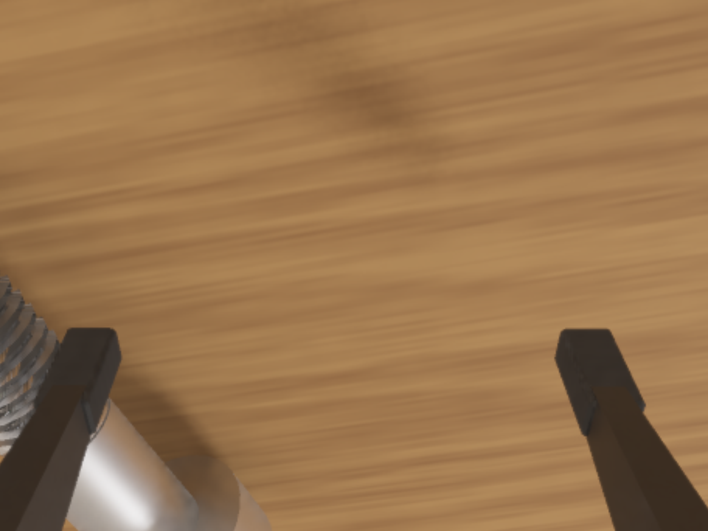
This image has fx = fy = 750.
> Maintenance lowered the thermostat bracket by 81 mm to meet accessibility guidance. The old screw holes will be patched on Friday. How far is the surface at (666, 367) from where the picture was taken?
The surface at (666, 367) sits about 154 mm away.
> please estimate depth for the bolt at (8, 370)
That's 115 mm.
